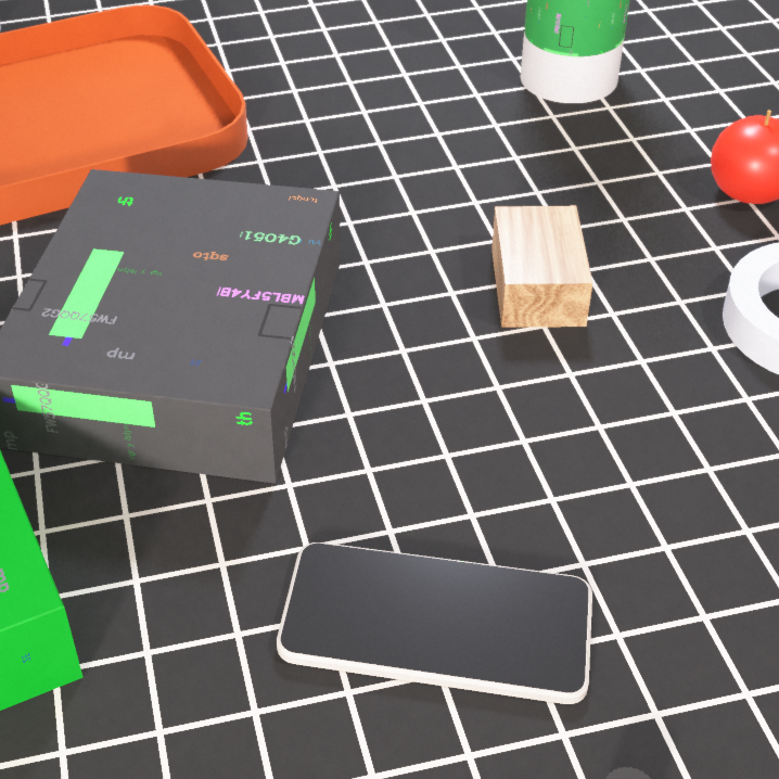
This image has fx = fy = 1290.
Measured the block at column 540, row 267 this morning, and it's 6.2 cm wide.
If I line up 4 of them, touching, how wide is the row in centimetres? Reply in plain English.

That comes to 24.8 cm.

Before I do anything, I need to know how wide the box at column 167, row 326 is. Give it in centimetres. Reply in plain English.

19.2 cm wide.

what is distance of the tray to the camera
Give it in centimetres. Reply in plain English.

The depth is 108.5 cm.

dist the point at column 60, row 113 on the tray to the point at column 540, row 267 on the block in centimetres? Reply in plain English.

Straight line: 45.4 cm.

